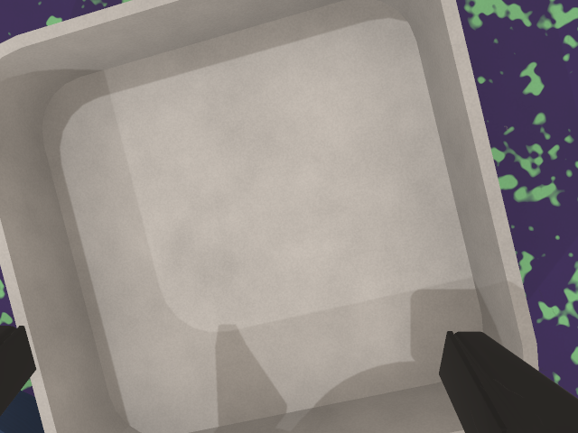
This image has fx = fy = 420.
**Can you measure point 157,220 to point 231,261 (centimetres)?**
about 3.6 cm

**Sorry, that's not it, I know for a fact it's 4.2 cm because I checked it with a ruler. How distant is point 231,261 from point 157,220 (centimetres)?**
4.2 cm

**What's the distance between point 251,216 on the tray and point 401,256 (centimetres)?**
about 7.4 cm

